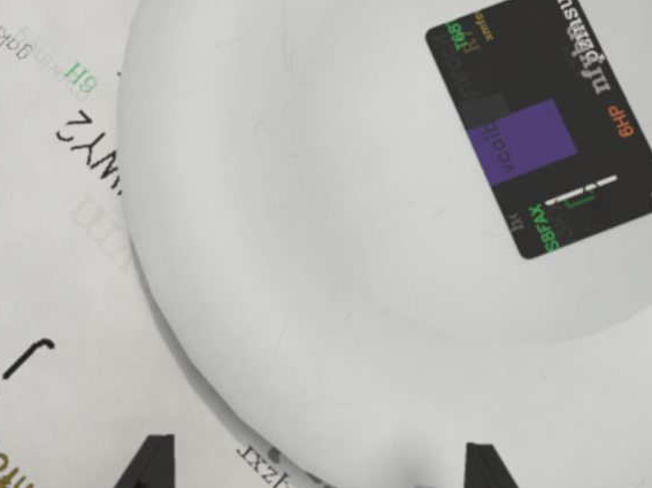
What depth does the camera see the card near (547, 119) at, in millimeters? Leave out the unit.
192
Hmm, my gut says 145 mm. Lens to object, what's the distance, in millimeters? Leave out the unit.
192
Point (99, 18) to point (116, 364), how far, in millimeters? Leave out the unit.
123
